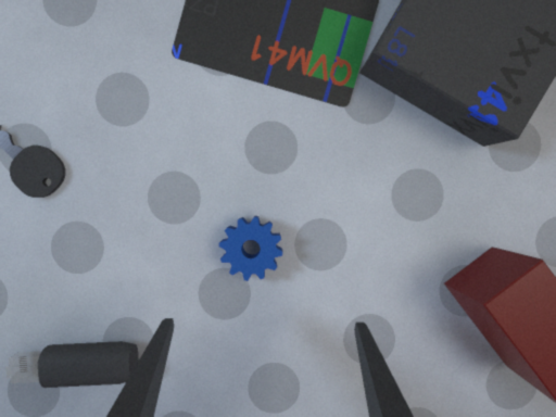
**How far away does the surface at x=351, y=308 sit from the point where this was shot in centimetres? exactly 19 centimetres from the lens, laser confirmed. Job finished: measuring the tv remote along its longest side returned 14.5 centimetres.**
19 centimetres

